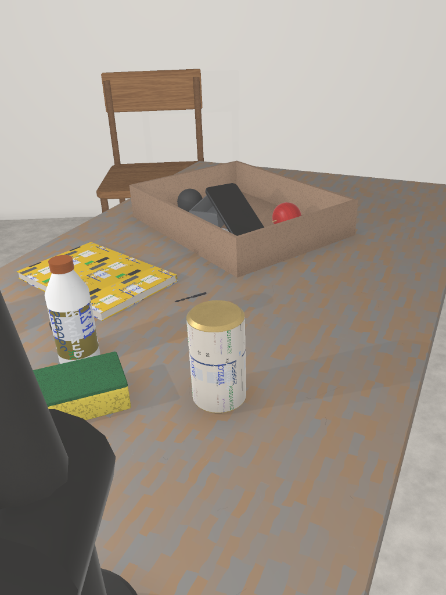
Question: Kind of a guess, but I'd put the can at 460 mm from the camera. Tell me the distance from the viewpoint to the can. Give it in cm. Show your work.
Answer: Real size ≈ 6.4 cm
Edge pixels: (189, 357), (245, 356)
Size in the image = √((245 - 189)² + (357 - 356)²) = 56 px
Focal length ≈ 540 px
Distance from the camera = focal length · real size / size in the image = 540 · 6.4 / 56 = 61.7 cm
